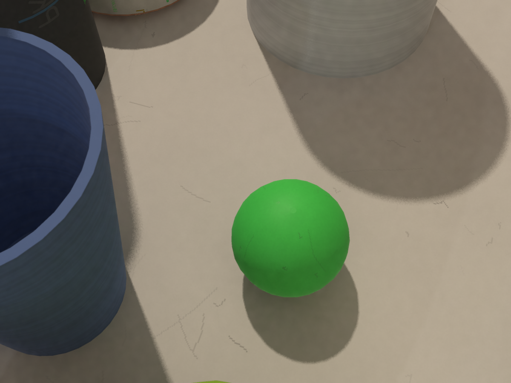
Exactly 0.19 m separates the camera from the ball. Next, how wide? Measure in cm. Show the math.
Depth ≈ 19.0 cm, as given
Edges: (231, 238), (349, 238)
Span in pixels = 349 - 231 = 118 px
Focal length ≈ 640 px
Physical span = depth · span in pixels / focal length = 19.0 · 118 / 640 = 3.5 cm
